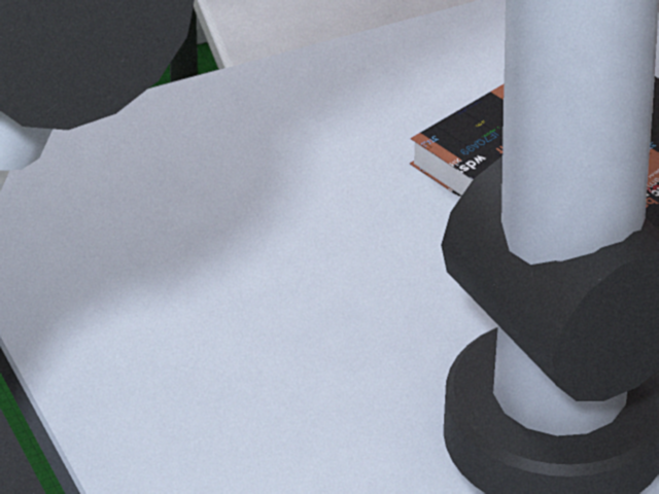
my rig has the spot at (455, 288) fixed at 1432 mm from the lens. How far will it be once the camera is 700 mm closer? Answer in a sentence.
That comes to 732 mm.
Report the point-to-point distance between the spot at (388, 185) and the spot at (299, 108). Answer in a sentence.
A straight line from the spot at (388, 185) to the spot at (299, 108) would be 89 mm long.
